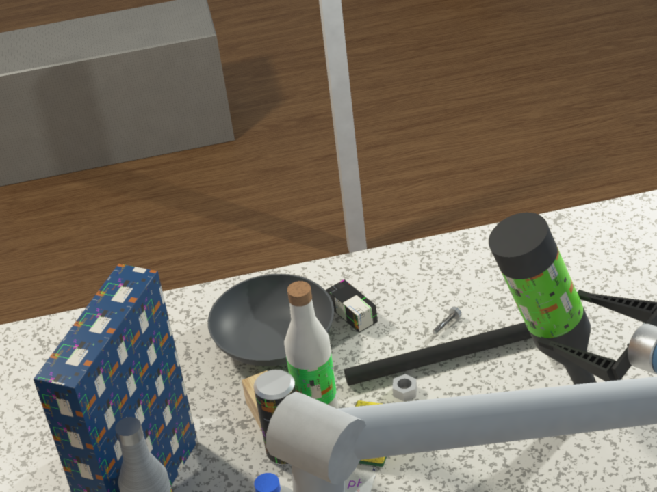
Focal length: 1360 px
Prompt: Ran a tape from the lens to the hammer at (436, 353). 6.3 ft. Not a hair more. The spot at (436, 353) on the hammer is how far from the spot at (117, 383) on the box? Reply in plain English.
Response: It comes to 1.7 ft.

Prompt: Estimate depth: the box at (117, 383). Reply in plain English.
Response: The depth is 5.3 ft.

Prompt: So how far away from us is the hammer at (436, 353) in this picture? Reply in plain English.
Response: The camera is 6.3 ft from the hammer at (436, 353).

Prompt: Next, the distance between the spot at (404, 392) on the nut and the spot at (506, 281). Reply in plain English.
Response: It comes to 0.9 ft.

